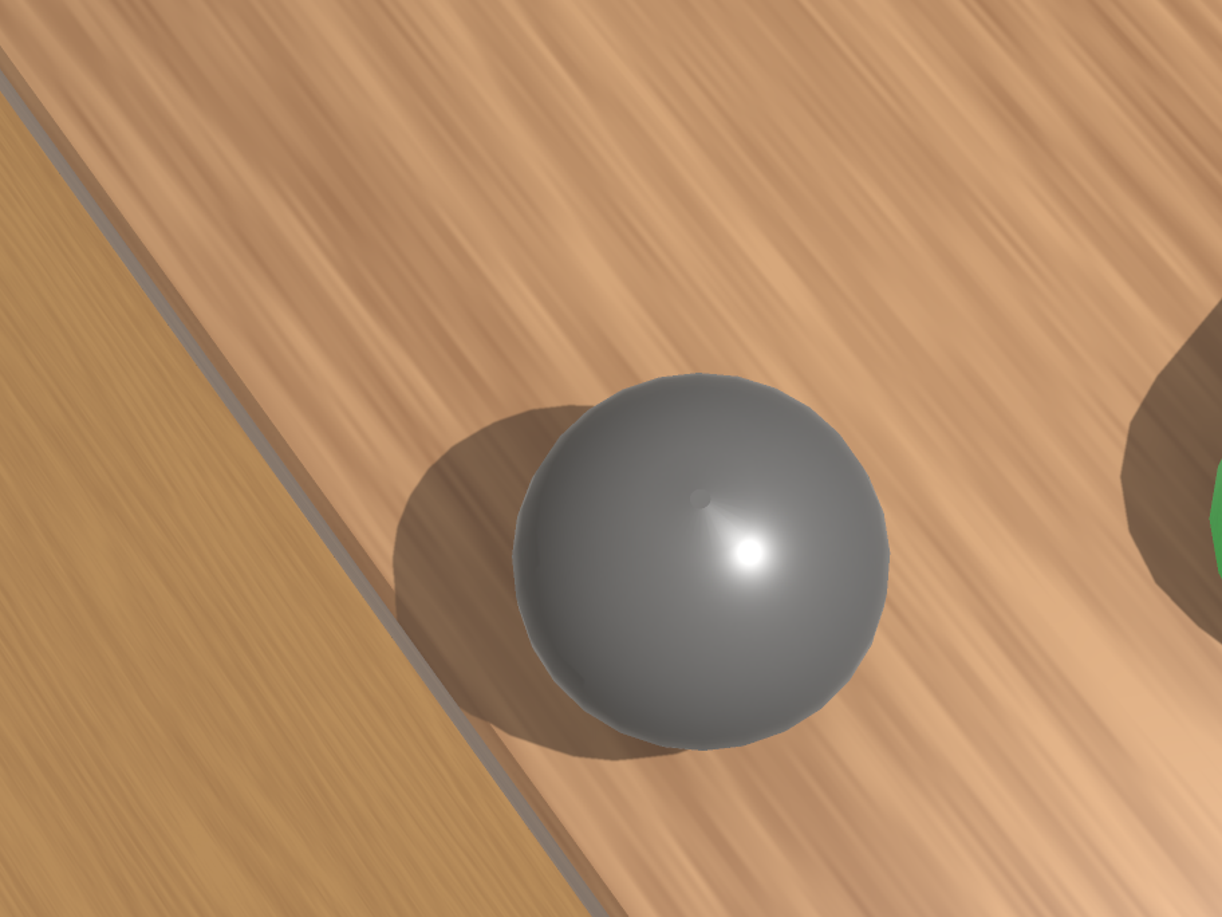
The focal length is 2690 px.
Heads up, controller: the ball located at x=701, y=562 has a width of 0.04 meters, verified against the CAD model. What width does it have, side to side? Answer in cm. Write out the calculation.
Physical span ≈ 4.0 cm, as given
No estimate is needed, so the answer is 4.0 cm.
